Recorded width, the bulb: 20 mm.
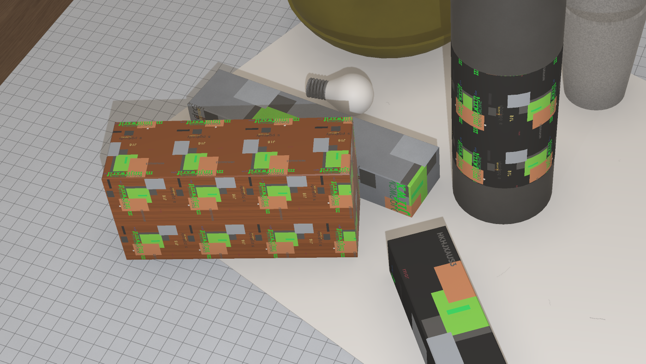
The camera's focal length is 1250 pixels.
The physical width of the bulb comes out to 20 mm.
